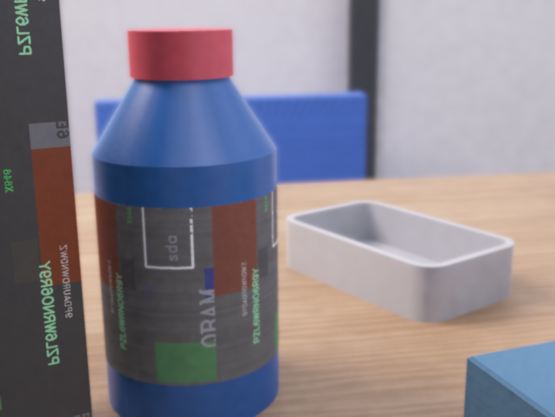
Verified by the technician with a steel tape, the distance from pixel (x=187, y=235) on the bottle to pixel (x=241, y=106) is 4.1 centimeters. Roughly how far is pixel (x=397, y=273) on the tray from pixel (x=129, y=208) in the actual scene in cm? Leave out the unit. 13.2
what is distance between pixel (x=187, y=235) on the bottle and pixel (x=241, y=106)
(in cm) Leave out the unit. 4.1
